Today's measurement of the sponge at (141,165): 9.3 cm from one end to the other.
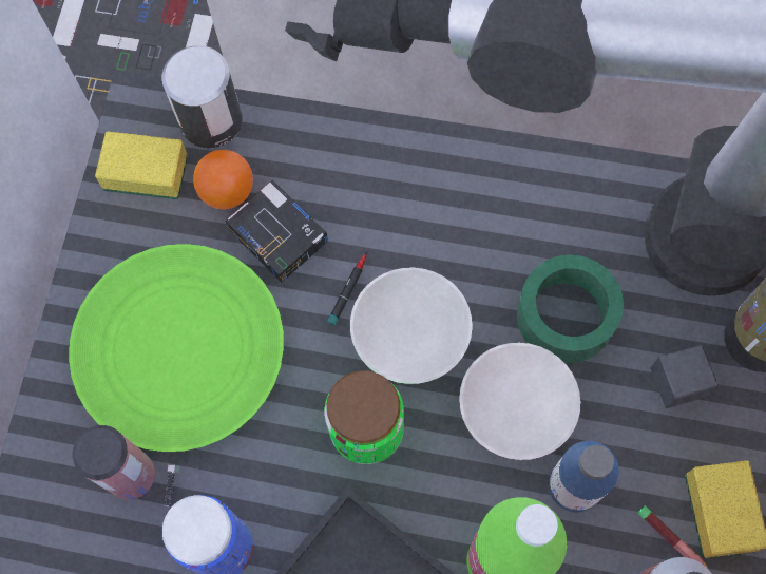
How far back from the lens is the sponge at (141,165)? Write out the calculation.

True size ≈ 9.3 cm (your figure)
Opposite edges: (99, 160), (184, 170)
Size in the image = √((184 - 99)² + (170 - 160)²) = 86 px
Focal length ≈ 1110 px
Distance from the camera = focal length × true size / size in the image = 1110 × 9.3 / 86 = 120.0 cm
